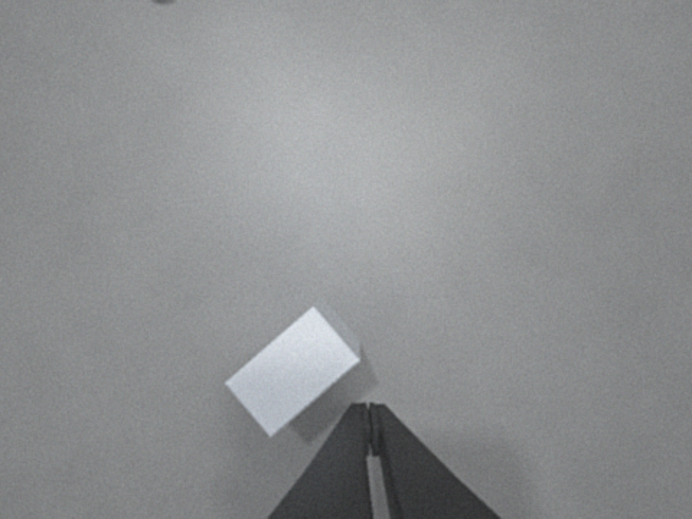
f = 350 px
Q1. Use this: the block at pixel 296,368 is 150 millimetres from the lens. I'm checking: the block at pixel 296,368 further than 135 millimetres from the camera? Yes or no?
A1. Yes.

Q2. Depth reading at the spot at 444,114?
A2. 194 millimetres.

